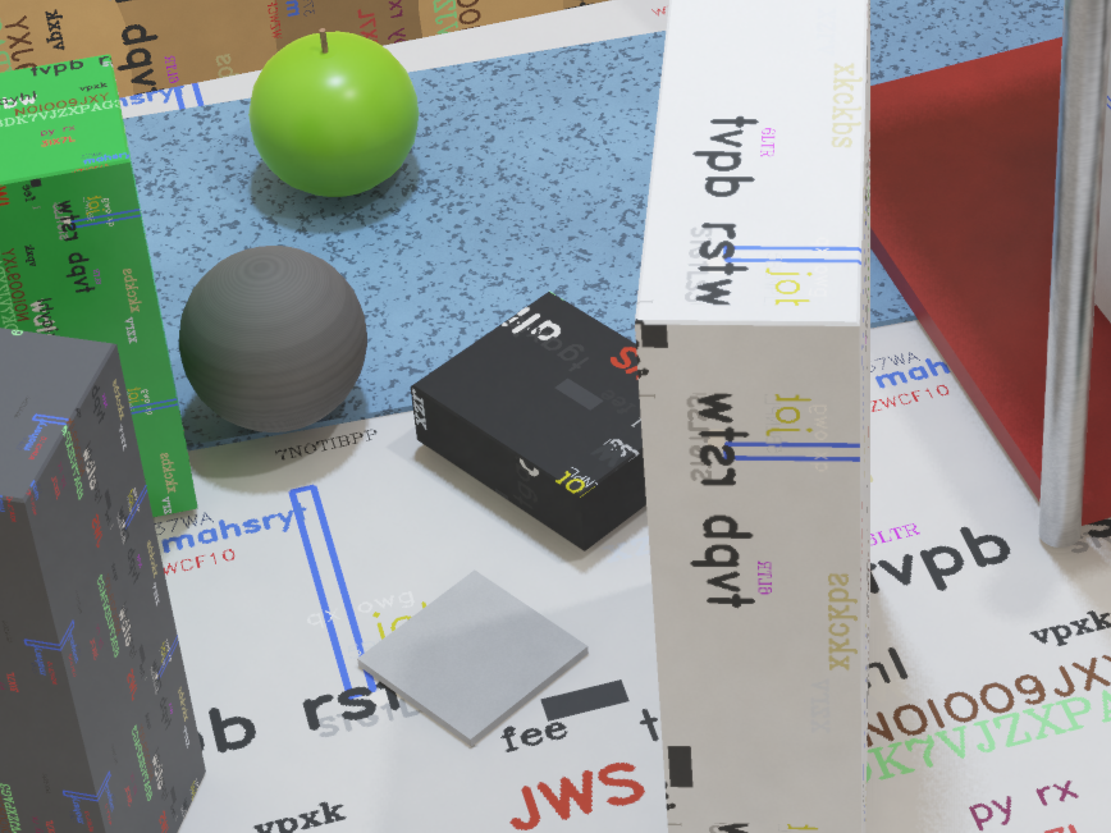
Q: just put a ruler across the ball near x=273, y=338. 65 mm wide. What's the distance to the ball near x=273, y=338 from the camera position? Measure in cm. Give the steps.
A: Actual size = 6.5 cm (from the question)
Opposite edges: (179, 339), (366, 339)
Apparent size = 366 − 179 = 187 px
Focal length ≈ 3130 px
Distance from the camera = focal length × actual size ÷ apparent size = 3130 × 6.5 ÷ 187 = 108.8 cm
